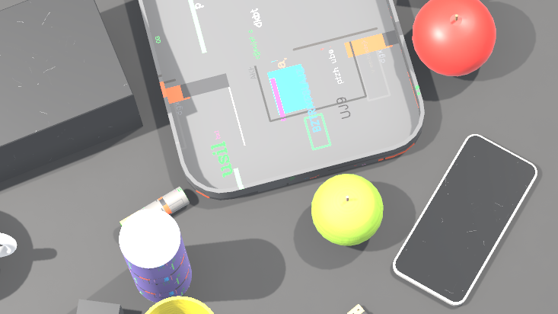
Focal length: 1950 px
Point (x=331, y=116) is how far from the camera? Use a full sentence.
In camera coordinates, point (x=331, y=116) has a depth of 1.84m.
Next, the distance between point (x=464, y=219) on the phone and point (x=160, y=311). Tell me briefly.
Straight-line distance, point (x=464, y=219) on the phone to point (x=160, y=311): 0.3m.
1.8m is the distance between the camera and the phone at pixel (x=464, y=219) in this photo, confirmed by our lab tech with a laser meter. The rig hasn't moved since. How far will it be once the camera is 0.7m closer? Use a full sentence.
Going by the figure you gave, it's 1.1m.
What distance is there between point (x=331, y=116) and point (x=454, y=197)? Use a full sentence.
In the real scene, point (x=331, y=116) and point (x=454, y=197) are separated by 0.14m, point to point.
